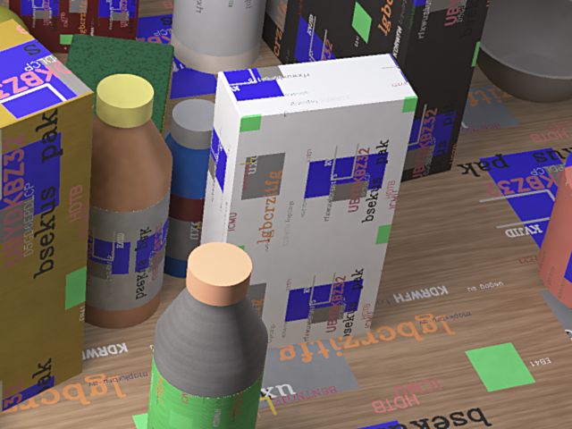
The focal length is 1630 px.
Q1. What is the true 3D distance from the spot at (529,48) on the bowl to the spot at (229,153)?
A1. 0.415 meters

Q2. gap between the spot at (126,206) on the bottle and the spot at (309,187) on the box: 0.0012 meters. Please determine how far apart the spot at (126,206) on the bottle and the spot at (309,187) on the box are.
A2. I think there's been a mix-up: it looks like 0.1 meters, not 0.0012 meters.

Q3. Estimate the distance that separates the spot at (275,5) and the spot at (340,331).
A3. 0.289 meters

